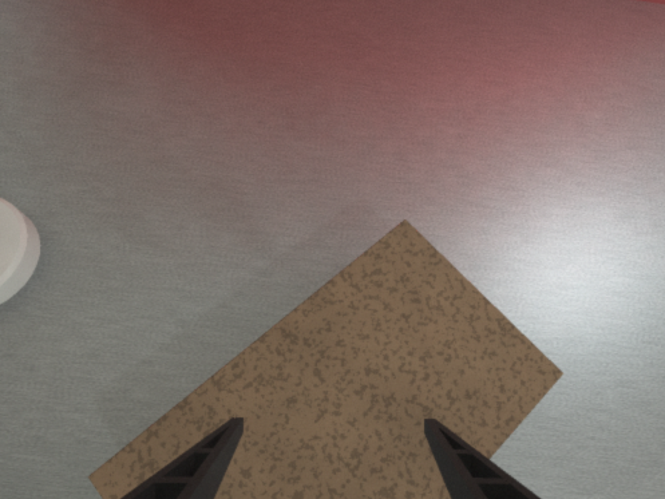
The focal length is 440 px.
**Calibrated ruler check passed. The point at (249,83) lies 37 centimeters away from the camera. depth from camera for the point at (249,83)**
The depth is 37 centimeters.

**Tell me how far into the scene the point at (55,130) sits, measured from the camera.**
Depth: 33.9 centimeters.

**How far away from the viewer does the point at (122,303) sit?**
It's 28.7 centimeters away.

